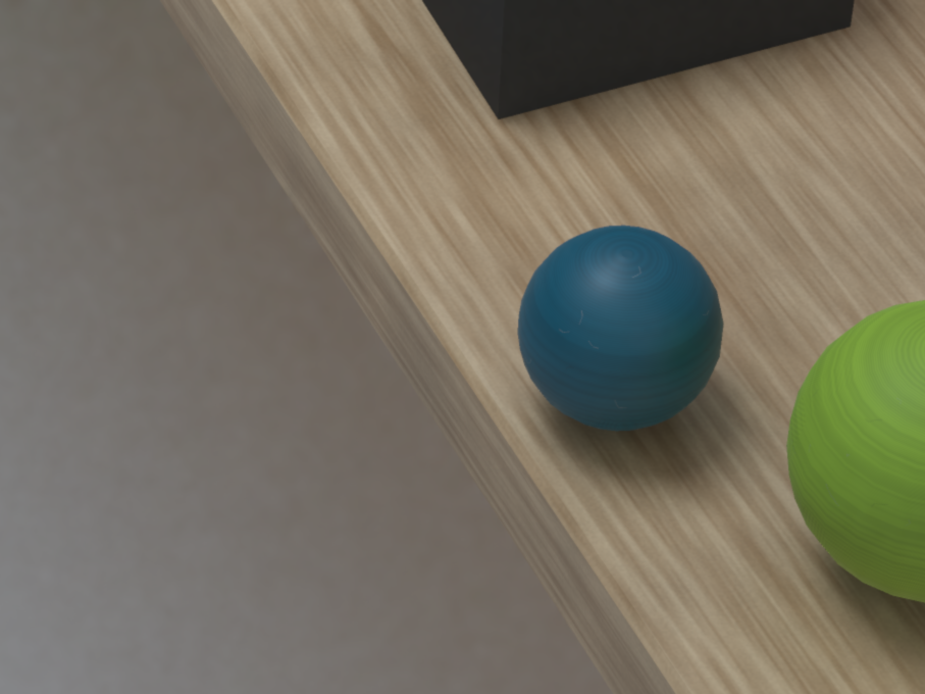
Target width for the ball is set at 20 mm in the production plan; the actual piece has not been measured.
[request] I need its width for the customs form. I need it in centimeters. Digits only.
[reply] 4.2
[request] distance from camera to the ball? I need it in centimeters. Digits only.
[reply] 73.7
